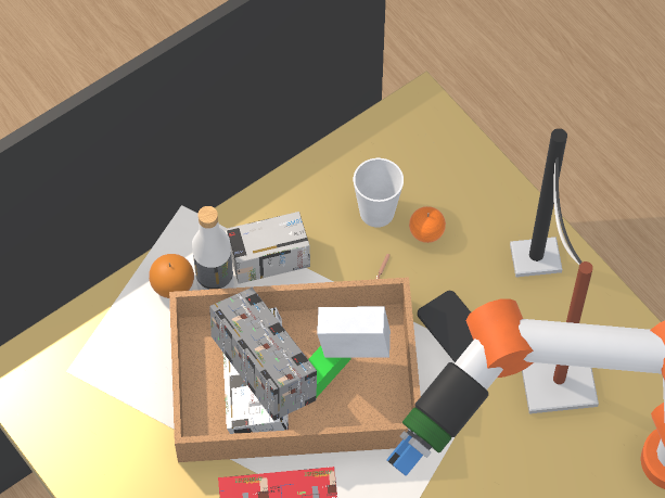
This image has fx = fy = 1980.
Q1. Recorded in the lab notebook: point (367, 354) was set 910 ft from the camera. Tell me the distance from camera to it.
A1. That 910 ft doesn't fit this picture. I'd estimate 10.1 ft.

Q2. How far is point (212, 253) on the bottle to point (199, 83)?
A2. It comes to 1 ft.

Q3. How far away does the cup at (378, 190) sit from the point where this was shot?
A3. That's 10.8 ft.

